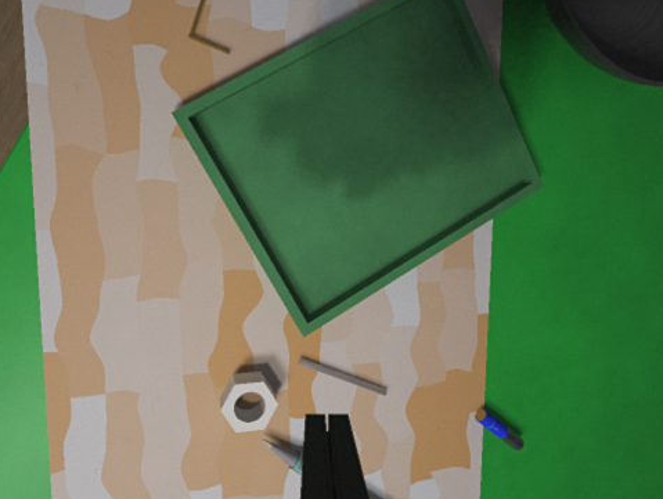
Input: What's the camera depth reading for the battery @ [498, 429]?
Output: about 35.2 centimeters
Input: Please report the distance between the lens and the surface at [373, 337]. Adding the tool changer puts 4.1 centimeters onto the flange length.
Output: about 32.4 centimeters
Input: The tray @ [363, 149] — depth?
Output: about 29.9 centimeters
